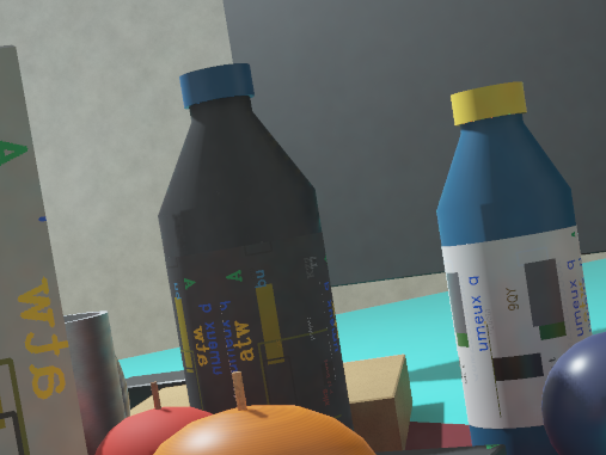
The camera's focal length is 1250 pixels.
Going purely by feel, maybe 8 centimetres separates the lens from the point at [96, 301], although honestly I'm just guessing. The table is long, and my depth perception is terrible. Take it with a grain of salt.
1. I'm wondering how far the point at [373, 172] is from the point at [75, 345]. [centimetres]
35.4
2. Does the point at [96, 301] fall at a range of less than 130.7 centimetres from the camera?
No.
